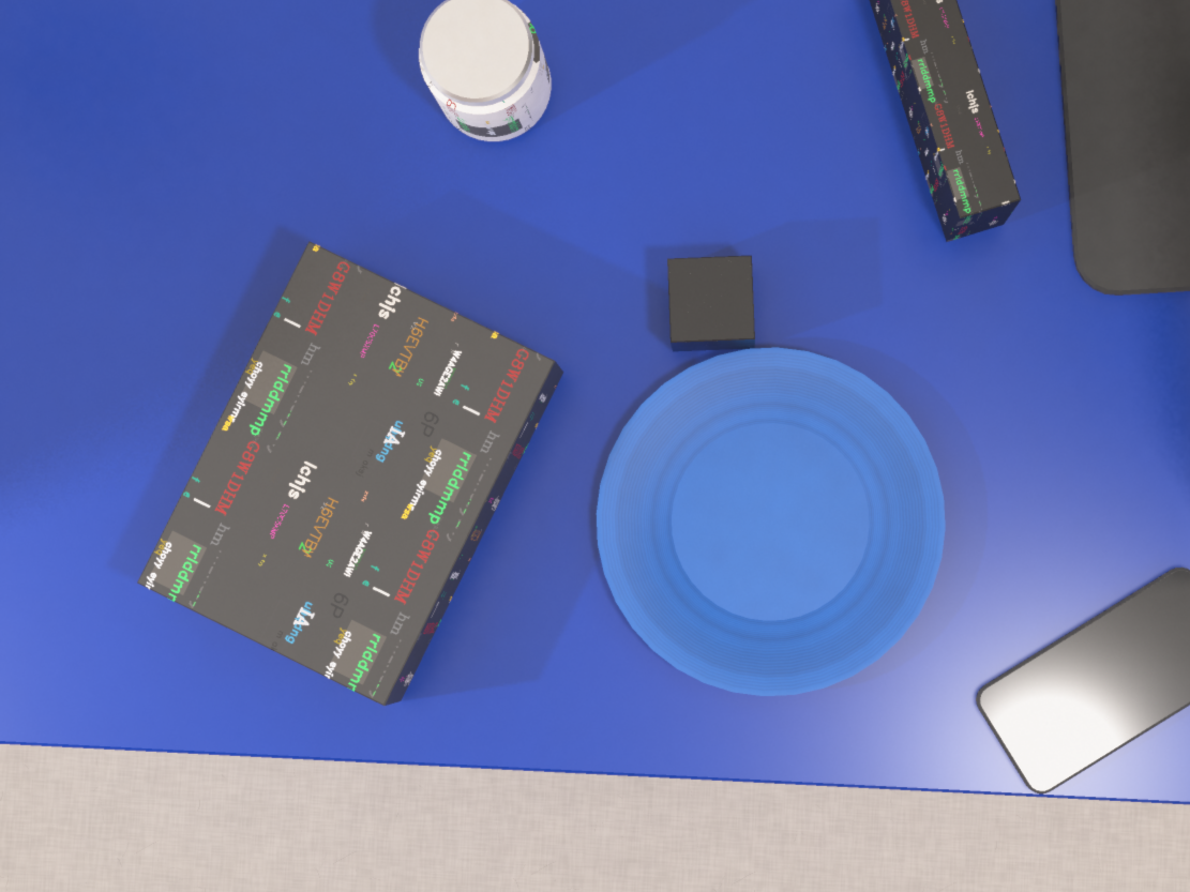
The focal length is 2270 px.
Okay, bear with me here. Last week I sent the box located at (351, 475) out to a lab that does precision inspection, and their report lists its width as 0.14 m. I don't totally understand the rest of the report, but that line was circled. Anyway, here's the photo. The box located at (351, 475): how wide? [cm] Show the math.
Real size ≈ 14.0 cm (your figure)
Answer: 14.0 cm
